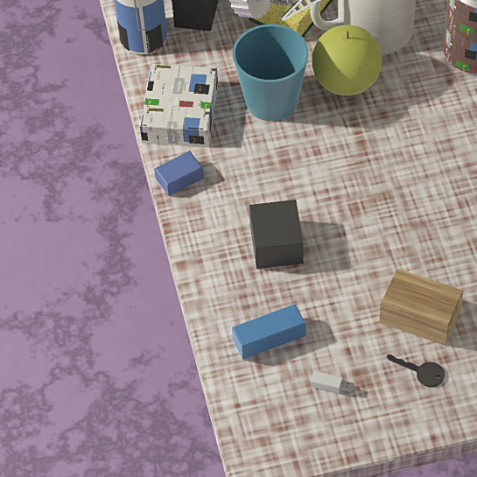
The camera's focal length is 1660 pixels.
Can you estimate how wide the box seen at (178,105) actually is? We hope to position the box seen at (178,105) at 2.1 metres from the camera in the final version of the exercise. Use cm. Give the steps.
Distance: about 174.6 cm
Opposite edges: (144, 103), (214, 107)
Size in the image = sqrt((214 - 144)^2 + (107 - 103)^2) = 70 px
Real size = distance * size in the image / focal length = 174.6 * 70 / 1660 = 7.4 cm
